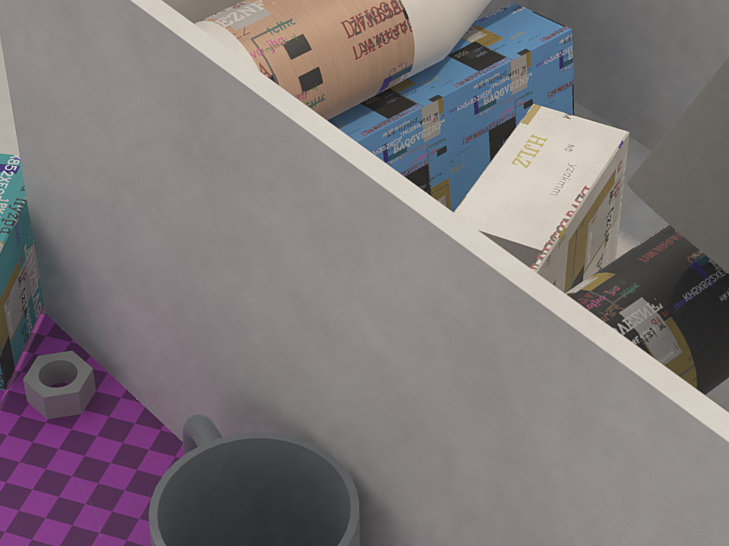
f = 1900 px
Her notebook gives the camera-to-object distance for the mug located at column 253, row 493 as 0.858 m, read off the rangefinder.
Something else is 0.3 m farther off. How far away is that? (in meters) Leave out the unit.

1.158

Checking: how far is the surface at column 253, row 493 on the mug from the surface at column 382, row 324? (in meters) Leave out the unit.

0.153

